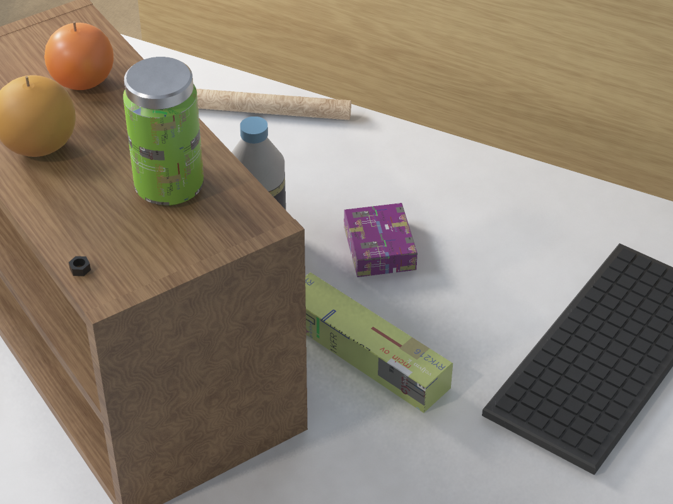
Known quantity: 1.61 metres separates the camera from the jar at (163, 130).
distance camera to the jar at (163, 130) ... 1.61 metres.
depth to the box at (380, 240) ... 2.13 metres.
